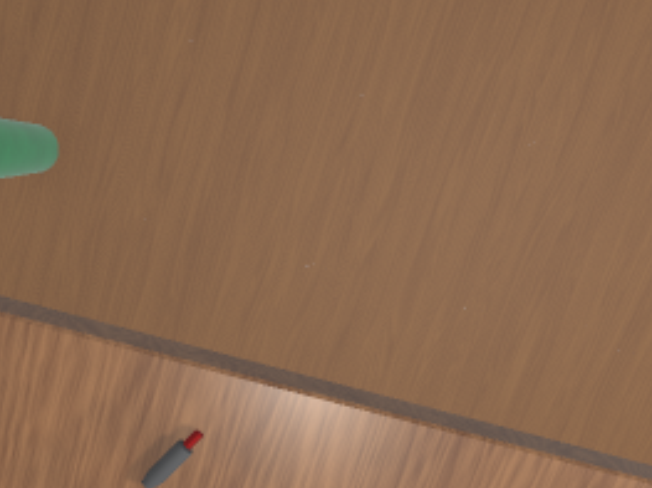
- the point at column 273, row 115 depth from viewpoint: 46.7in.
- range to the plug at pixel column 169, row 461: 11.7in.
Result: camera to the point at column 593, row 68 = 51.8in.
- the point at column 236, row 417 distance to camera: 12.3in.
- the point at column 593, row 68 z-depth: 51.8in.
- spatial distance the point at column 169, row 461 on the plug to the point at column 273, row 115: 37.7in.
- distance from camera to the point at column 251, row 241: 47.8in.
